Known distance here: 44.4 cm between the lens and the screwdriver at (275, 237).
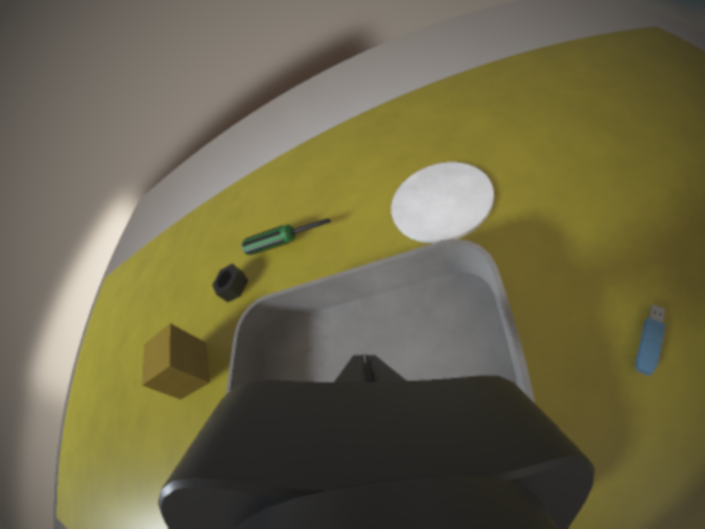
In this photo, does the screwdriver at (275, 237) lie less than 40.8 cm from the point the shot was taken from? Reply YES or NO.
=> NO.
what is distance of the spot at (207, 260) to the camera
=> 54.9 cm.
